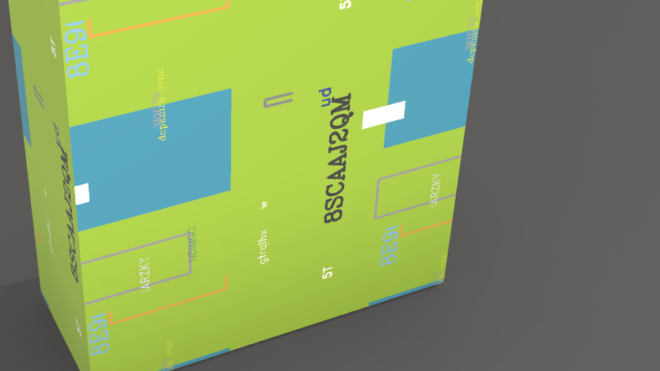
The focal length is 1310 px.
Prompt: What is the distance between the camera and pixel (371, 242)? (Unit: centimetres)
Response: 25.4 cm

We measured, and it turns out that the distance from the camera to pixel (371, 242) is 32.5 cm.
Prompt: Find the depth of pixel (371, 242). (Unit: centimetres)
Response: 32.5 cm

